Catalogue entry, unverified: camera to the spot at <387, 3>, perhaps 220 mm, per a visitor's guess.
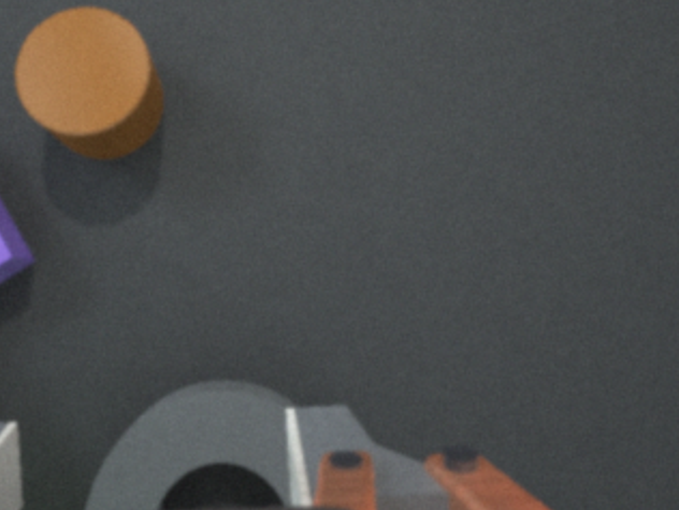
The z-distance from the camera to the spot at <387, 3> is 188 mm.
